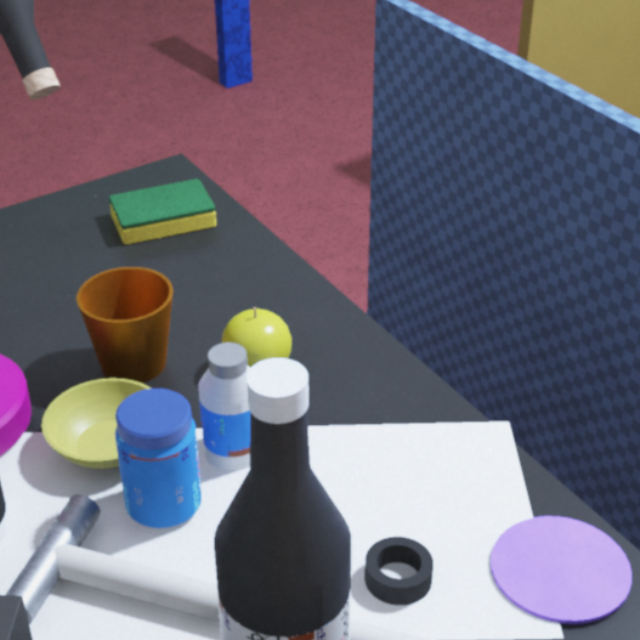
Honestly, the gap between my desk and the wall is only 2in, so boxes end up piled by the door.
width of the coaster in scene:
4in
